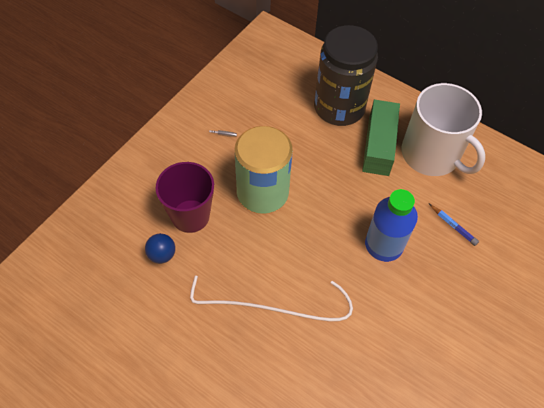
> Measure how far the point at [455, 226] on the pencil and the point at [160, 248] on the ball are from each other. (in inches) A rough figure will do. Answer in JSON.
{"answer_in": 16}
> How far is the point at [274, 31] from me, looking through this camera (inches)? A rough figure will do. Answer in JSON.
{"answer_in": 41}
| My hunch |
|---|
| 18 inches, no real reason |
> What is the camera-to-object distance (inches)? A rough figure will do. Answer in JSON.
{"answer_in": 41}
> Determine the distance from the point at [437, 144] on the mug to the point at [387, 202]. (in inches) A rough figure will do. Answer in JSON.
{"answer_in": 5}
